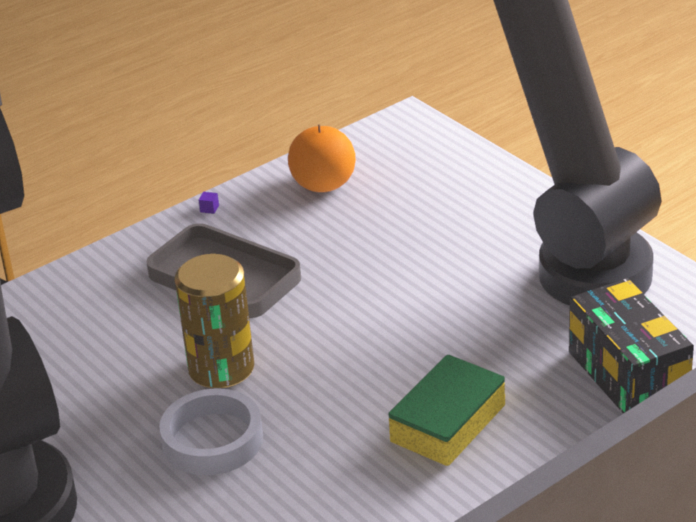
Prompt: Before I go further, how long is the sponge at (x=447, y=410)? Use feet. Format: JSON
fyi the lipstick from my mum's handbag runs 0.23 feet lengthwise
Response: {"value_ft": 0.4}

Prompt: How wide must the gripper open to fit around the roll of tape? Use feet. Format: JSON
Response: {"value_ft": 0.3}

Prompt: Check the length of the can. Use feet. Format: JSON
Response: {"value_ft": 0.4}

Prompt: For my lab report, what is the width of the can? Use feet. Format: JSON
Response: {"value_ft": 0.2}

